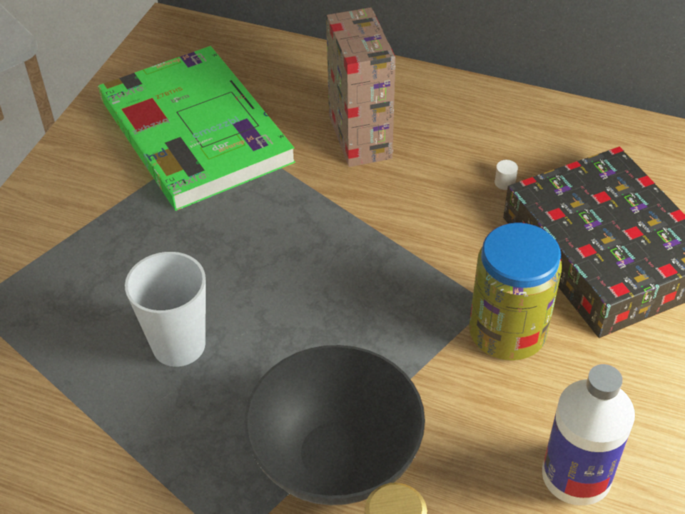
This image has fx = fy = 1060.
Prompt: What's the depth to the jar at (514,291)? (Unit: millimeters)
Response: 1069 millimeters

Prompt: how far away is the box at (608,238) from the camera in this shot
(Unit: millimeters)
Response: 1202 millimeters

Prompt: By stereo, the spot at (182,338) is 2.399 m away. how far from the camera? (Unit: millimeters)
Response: 2399 millimeters

